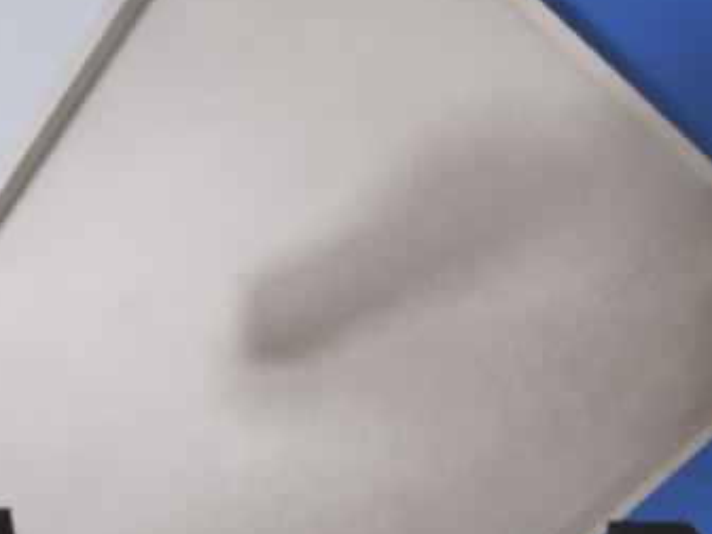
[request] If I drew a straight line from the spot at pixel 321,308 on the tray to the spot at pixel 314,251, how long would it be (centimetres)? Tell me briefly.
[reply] 1.6 centimetres or so.
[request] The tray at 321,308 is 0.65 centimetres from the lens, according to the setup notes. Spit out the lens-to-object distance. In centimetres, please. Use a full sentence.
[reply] About 16.7 centimetres, going by the photo. Is 0.65 centimetres a typo?
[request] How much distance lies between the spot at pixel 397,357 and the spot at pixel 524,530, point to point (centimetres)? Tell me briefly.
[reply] 6.7 centimetres or so.
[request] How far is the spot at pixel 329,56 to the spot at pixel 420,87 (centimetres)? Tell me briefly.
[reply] They're about 2.3 centimetres apart.
